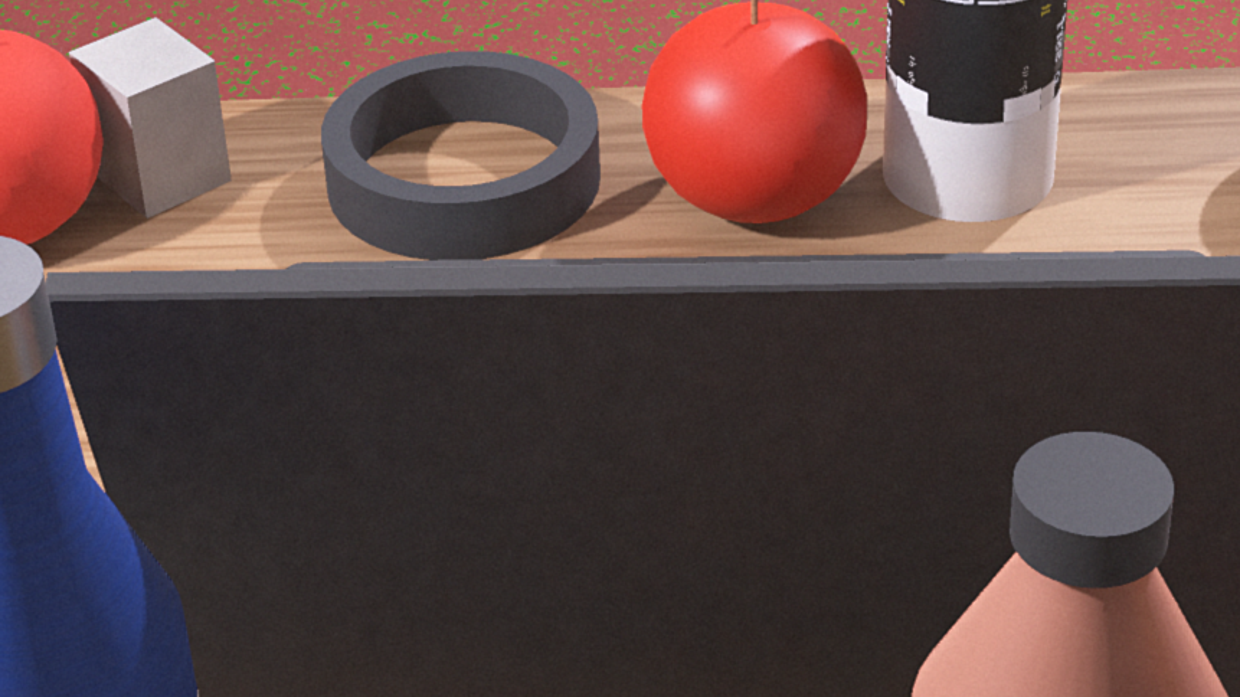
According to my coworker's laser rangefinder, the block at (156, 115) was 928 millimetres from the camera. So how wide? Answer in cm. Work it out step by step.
Distance from the camera = 92.8 cm, as given
Edges: (101, 129), (218, 102)
Size in the image = √((218 − 101)² + (129 − 102)²) = 120 px
Focal length ≈ 2690 px
Actual size = distance from the camera × size in the image / focal length = 92.8 × 120 / 2690 = 4.1 cm
